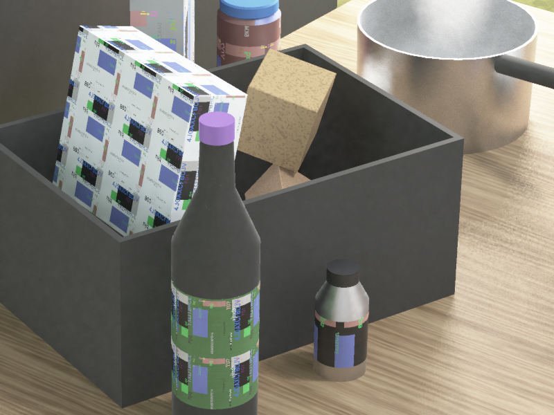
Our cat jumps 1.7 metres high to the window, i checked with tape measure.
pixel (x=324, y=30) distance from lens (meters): 2.92
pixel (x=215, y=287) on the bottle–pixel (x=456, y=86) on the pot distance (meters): 0.63
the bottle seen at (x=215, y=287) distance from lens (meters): 2.03
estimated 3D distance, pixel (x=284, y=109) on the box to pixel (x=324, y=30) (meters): 0.64
